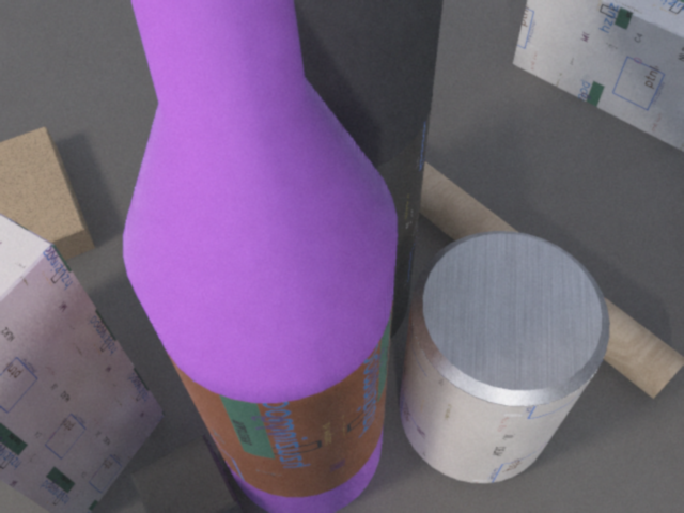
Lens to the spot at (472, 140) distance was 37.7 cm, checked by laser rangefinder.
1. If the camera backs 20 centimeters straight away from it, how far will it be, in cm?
57.7
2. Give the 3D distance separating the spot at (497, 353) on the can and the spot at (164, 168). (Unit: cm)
12.2
